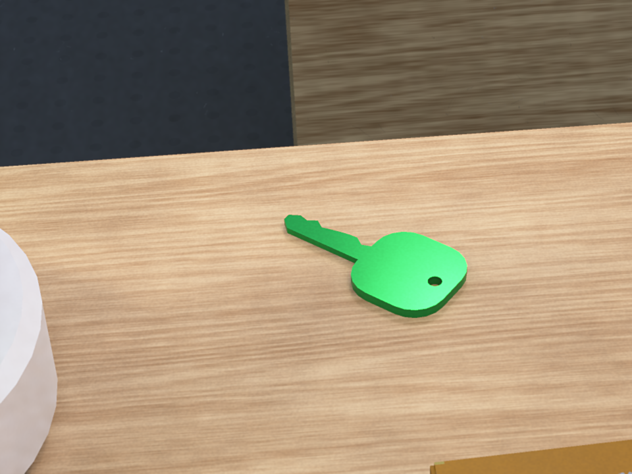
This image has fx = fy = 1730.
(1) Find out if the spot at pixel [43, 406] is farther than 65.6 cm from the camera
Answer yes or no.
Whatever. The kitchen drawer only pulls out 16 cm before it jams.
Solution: no
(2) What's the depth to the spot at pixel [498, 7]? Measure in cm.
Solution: 147.6 cm
